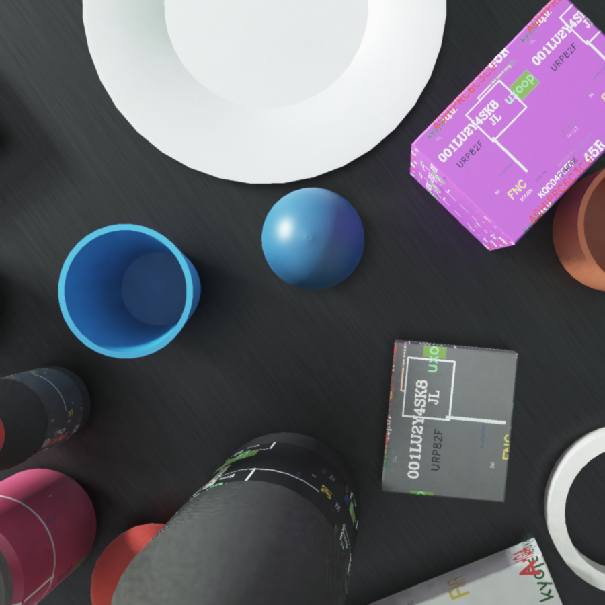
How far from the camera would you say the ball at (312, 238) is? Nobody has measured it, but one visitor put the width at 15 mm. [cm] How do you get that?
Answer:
Actual span ≈ 5.5 cm
Edges: (263, 230), (363, 247)
Span in pixels = √((363 - 263)² + (247 - 230)²) = 101 px
Focal length ≈ 1160 px
Depth = focal length × actual span / span in pixels = 1160 × 5.5 / 101 = 63.2 cm
